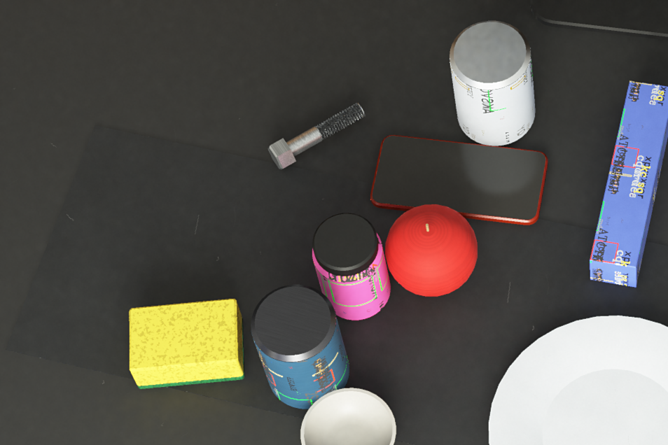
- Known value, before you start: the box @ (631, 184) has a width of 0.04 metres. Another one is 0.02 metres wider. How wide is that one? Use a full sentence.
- Going by the figure you gave, it's 0.06 metres.
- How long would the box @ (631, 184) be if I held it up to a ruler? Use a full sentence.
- The true length of the box @ (631, 184), not its pixel size, is 0.17 metres.
